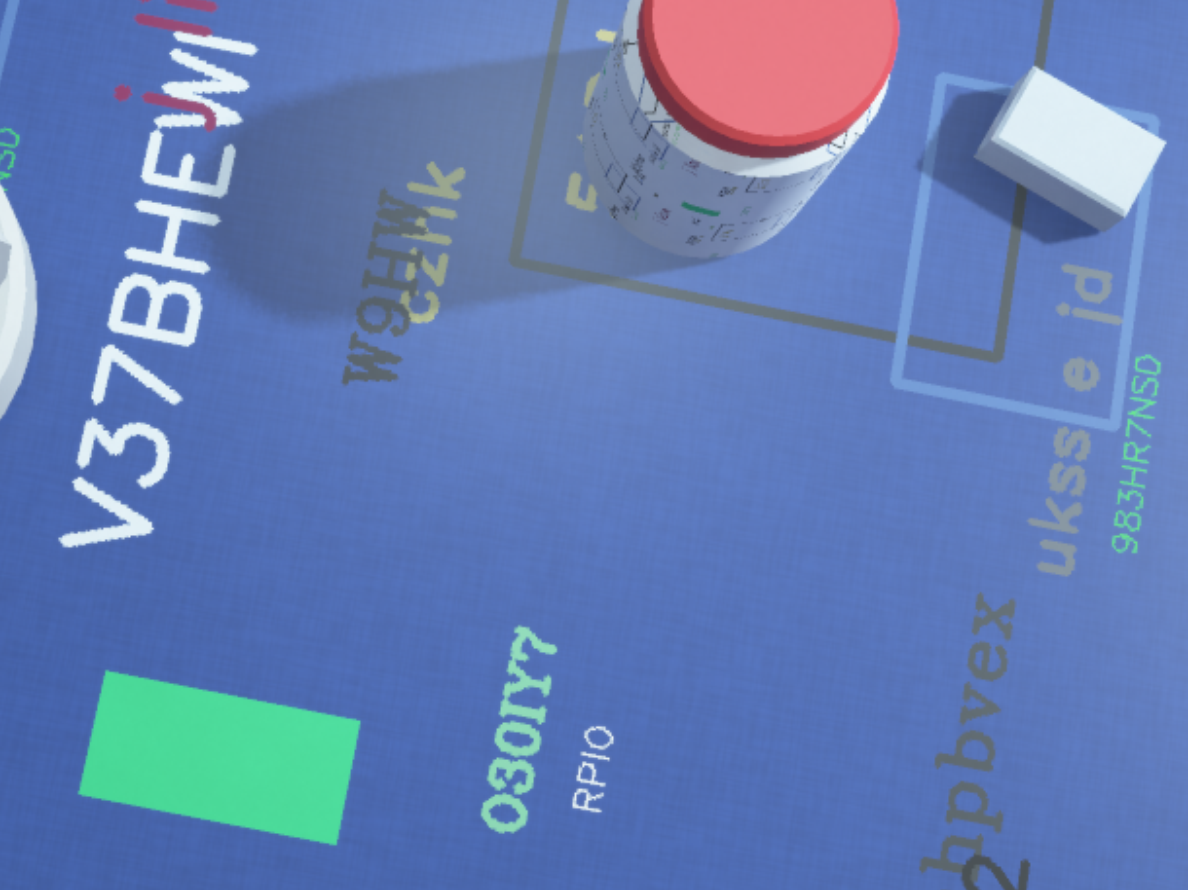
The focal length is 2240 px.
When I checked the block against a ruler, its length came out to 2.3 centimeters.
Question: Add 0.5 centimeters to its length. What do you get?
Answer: 2.8 centimeters

